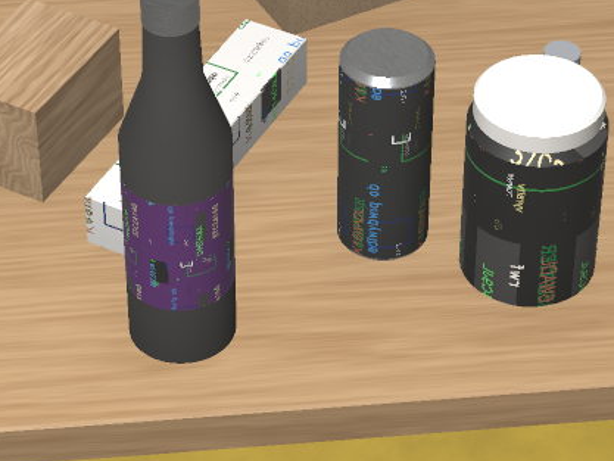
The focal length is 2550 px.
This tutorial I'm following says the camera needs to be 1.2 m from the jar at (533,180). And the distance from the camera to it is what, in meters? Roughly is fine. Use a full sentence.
The z-distance from the camera to the jar at (533,180) is 1.4 m.

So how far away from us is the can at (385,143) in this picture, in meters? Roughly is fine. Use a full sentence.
The can at (385,143) is at a depth of 1.4 m.

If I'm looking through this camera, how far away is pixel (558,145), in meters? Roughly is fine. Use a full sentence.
The camera depth at pixel (558,145) is 1.4 m.

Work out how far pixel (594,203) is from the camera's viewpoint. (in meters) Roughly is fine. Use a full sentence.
The camera is separated from pixel (594,203) by 1.4 m.

